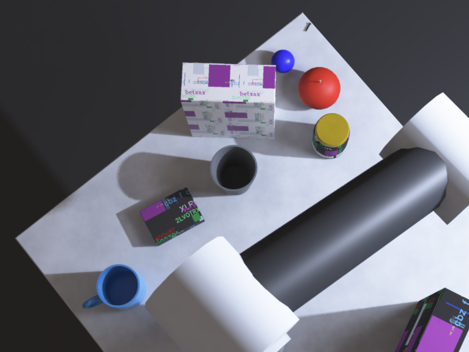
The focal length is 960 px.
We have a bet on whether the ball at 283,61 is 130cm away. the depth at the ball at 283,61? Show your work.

Real size ≈ 4.1 cm
Opposite edges: (271, 61), (294, 61)
Size in pixels = 294 - 271 = 23 px
Distance = focal length * real size / size in pixels = 960 * 4.1 / 23 = 171.1 cm
